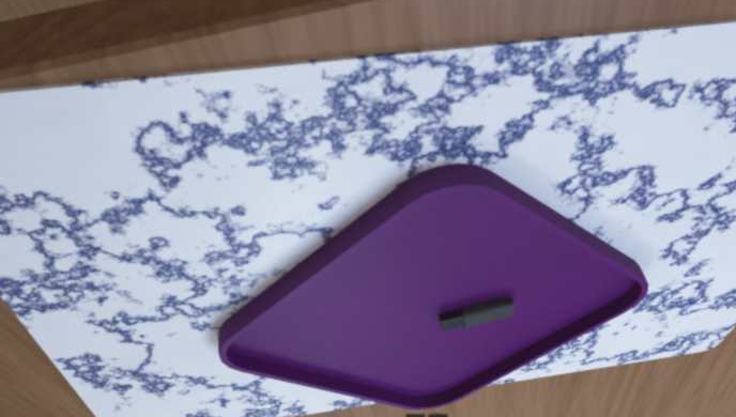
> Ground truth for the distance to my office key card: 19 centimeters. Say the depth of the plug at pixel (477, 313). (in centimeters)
In camera coordinates, the plug at pixel (477, 313) has a depth of 34.7 centimeters.
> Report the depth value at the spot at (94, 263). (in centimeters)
The spot at (94, 263) has a depth from the camera of 27.8 centimeters.
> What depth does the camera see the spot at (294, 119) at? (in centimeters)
The z-distance from the camera to the spot at (294, 119) is 23.4 centimeters.
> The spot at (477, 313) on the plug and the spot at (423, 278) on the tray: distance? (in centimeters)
The spot at (477, 313) on the plug and the spot at (423, 278) on the tray are 4.3 centimeters apart.
